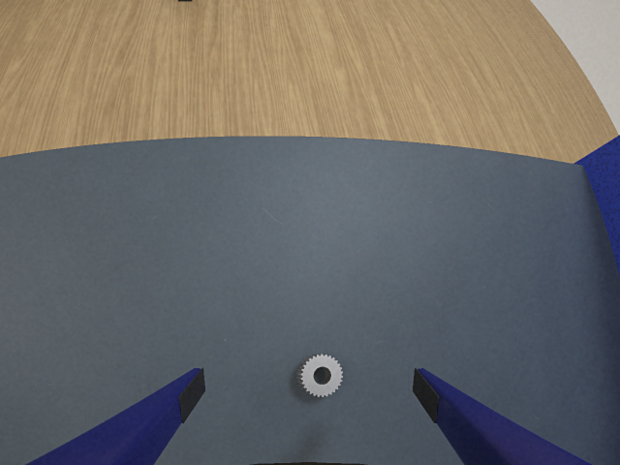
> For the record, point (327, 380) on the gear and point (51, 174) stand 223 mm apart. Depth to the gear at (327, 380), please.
That's 183 mm.
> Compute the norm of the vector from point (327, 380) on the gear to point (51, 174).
Straight line: 223 mm.
